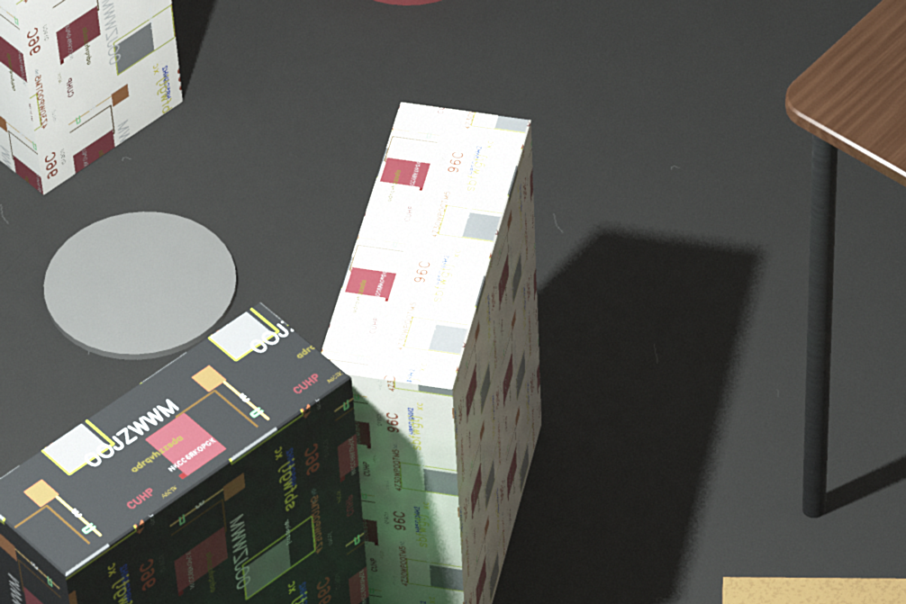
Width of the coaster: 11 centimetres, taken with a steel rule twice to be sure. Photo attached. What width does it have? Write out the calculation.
Physical size = 11.0 cm (your figure)
There's nothing to calculate: the width is 11.0 cm.
